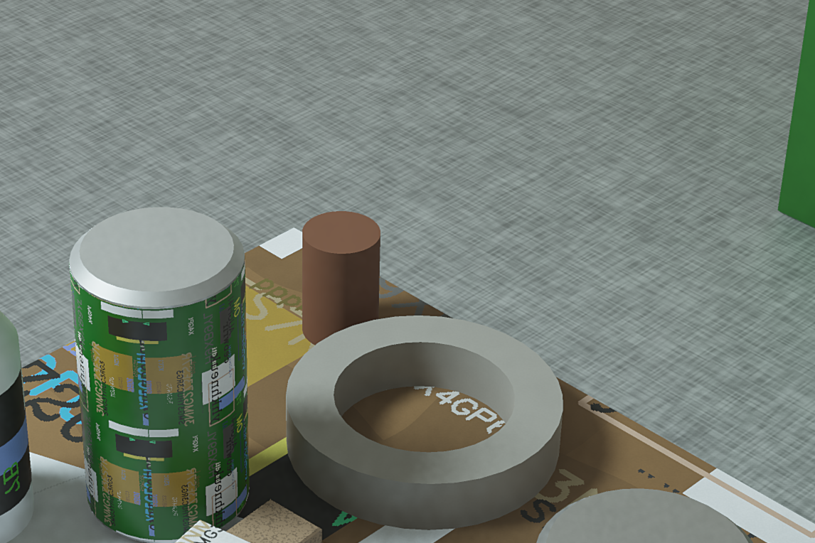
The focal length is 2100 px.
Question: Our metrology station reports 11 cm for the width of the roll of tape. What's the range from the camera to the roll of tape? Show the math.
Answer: Physical size ≈ 11.0 cm (your figure)
Edge pixels: (286, 422), (561, 422)
Size in pixels = 561 − 286 = 275 px
Depth = focal length × physical size ÷ size in pixels = 2100 × 11.0 ÷ 275 = 84.0 cm
